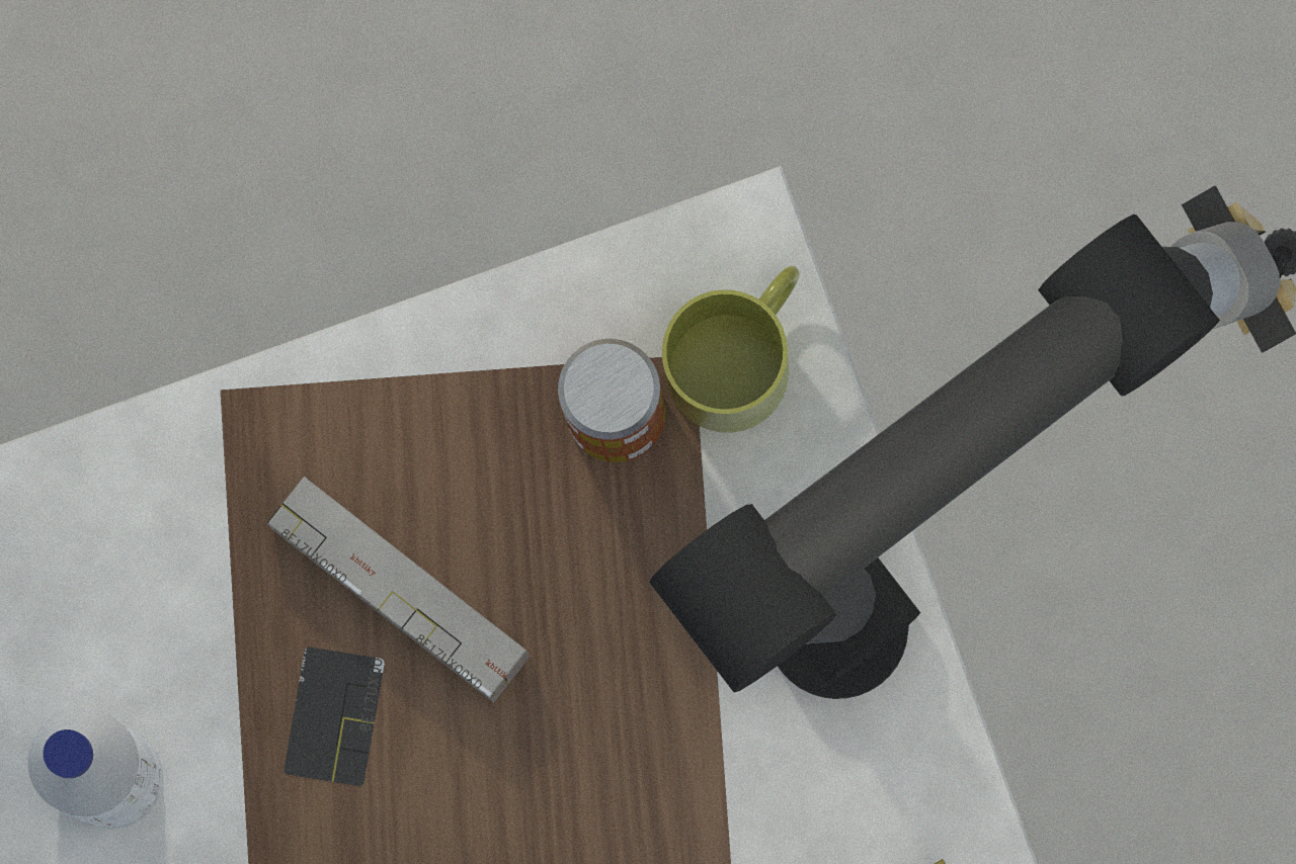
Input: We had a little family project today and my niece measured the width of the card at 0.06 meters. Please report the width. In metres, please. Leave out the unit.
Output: 0.06
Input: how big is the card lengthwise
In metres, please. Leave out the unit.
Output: 0.1
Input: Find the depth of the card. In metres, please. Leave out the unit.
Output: 3.95
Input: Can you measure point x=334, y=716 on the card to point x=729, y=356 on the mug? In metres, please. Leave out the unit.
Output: 0.4
